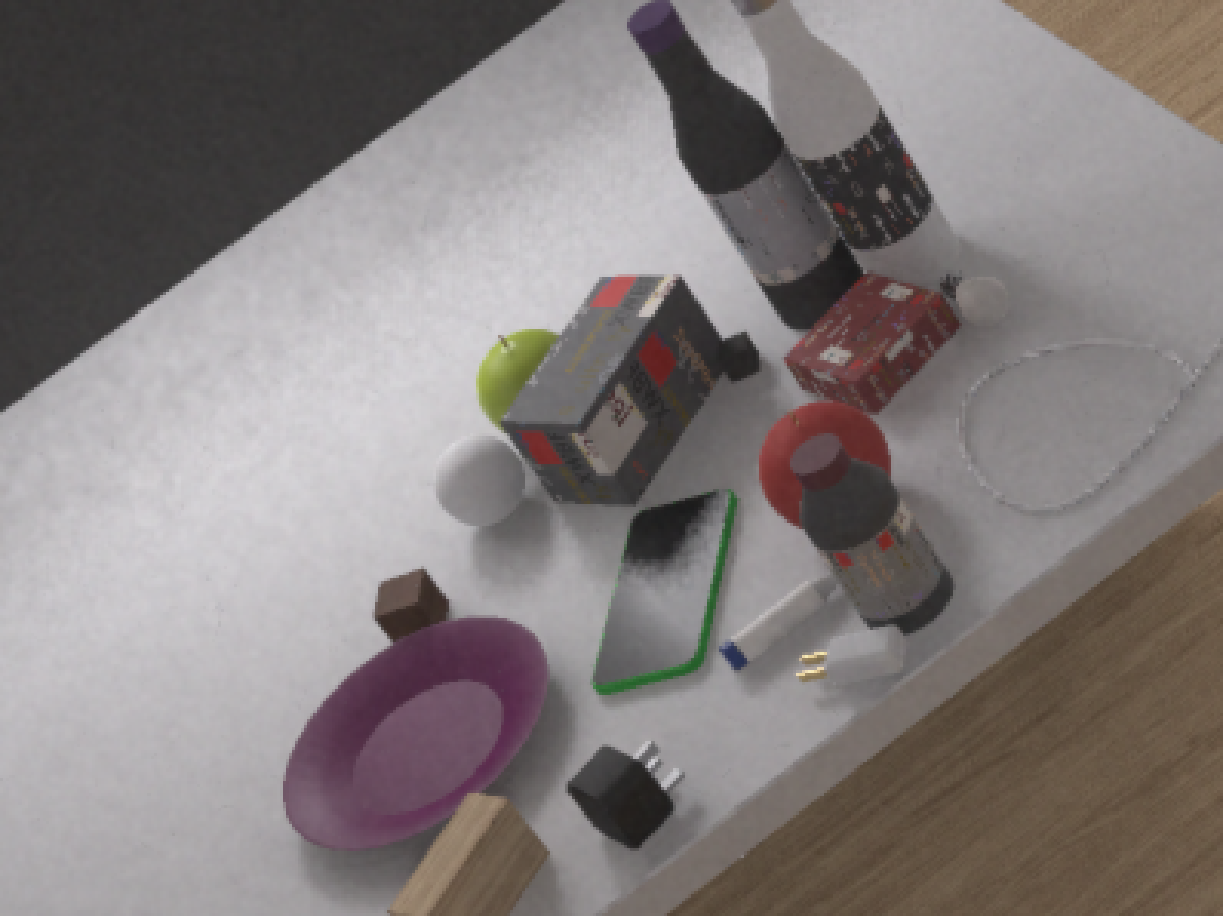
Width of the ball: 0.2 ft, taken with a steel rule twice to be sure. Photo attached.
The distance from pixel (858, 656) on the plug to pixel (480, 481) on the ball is 1.3 ft.
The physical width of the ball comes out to 0.2 ft.
